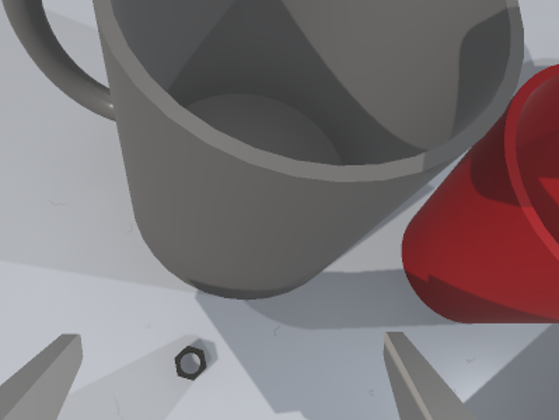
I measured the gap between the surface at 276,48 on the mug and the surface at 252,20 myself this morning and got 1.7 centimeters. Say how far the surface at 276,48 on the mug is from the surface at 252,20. 1.7 centimeters
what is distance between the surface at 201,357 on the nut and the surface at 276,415 3.1 centimeters
